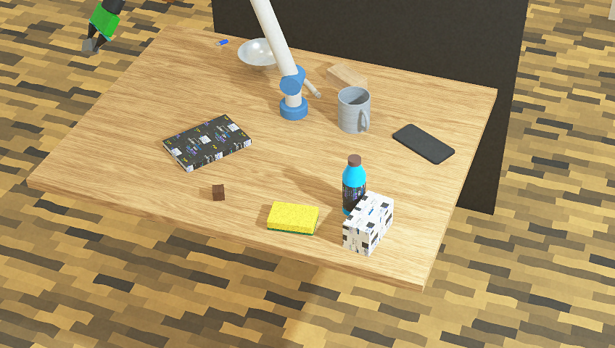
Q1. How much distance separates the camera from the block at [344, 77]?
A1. It's 242 centimeters away.

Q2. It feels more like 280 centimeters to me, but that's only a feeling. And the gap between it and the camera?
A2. Roughly 242 centimeters from the viewpoint.

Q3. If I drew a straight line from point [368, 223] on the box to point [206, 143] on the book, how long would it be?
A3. About 53 centimeters, straight-line.

